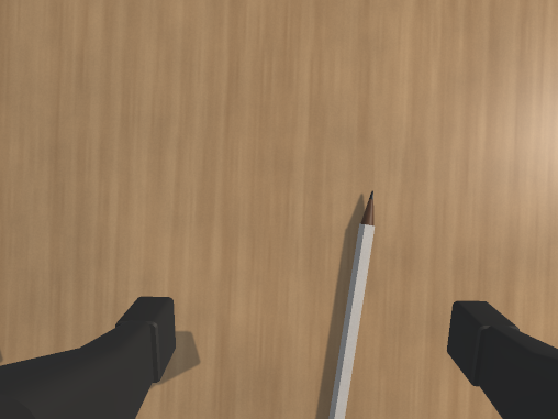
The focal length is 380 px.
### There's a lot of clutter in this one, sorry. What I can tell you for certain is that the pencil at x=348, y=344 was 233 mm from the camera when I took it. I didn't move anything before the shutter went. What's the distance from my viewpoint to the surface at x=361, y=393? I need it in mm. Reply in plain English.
241 mm from the camera.

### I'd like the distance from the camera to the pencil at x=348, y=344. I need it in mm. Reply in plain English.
233 mm from the camera.

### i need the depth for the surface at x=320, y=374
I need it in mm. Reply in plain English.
Depth: 241 mm.

